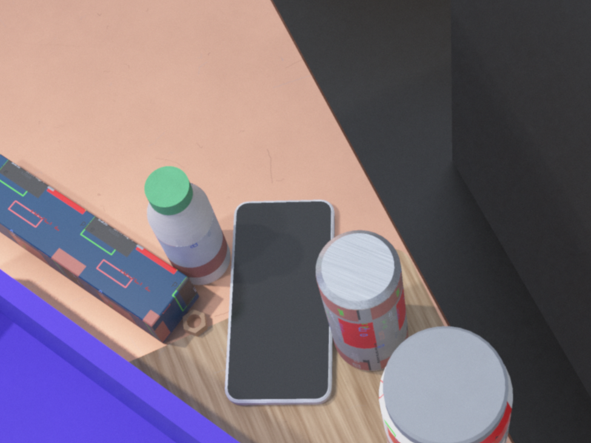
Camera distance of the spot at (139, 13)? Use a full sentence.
Seen from the camera, the spot at (139, 13) lies at a depth of 1028 millimetres.
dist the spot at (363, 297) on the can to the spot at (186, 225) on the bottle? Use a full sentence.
From the spot at (363, 297) on the can to the spot at (186, 225) on the bottle it is 145 millimetres.
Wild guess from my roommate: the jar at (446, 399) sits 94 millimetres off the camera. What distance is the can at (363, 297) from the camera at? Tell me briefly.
The depth of the can at (363, 297) is 760 millimetres.
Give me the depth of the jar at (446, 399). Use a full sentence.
The z-distance from the camera to the jar at (446, 399) is 709 millimetres.
